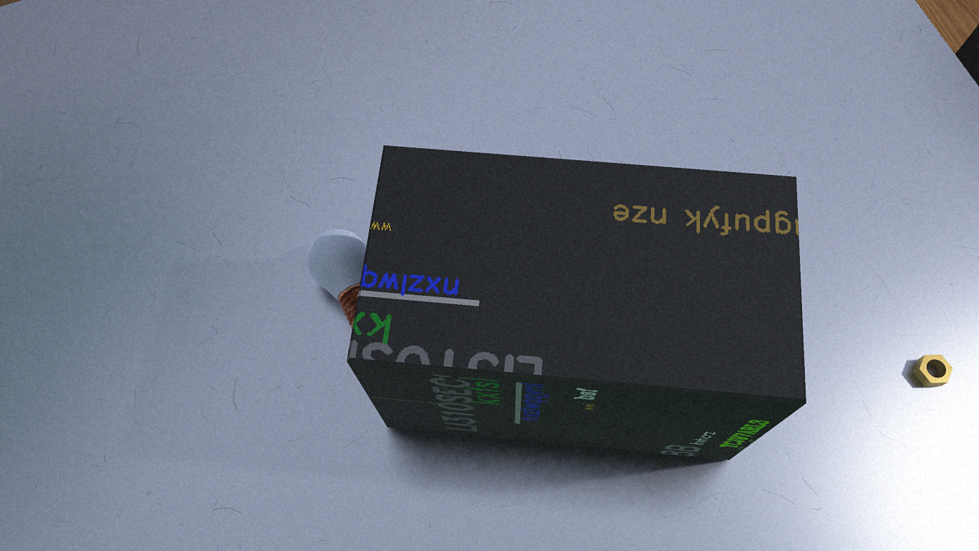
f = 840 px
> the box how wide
Just about 11.2 centimeters.
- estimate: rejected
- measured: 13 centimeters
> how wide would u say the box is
13 centimeters
